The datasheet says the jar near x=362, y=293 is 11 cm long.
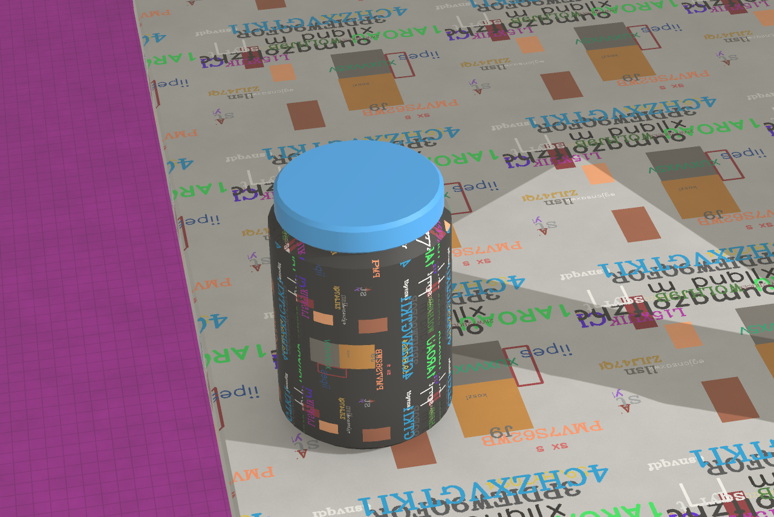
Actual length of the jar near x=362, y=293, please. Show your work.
Actual size ≈ 11.0 cm, as given
No estimate is needed, so the answer is 11.0 cm.
